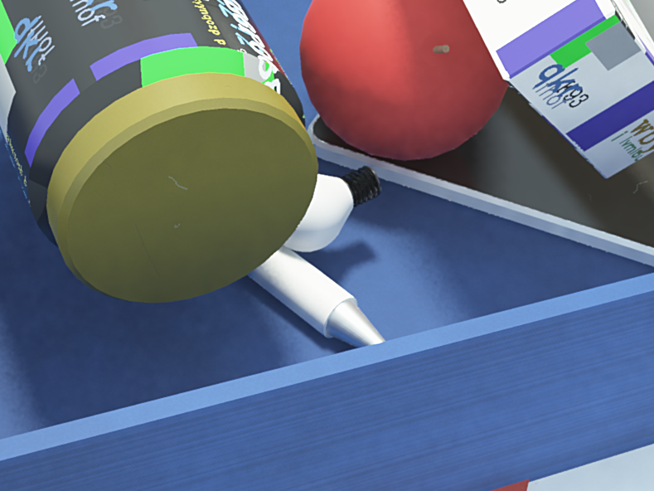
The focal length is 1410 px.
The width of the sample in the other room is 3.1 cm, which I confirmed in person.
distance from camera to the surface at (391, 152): 50.4 cm
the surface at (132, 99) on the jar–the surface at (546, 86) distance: 12.9 cm
